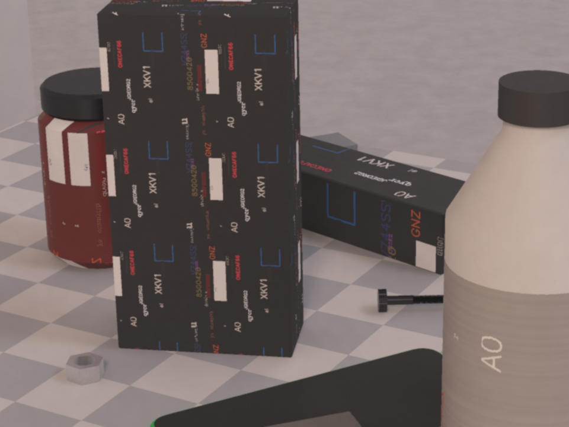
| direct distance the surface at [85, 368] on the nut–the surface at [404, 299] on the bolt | 172 mm. |
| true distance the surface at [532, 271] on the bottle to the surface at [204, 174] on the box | 209 mm. |
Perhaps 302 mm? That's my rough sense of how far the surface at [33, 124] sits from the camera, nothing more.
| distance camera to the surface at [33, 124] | 1104 mm. |
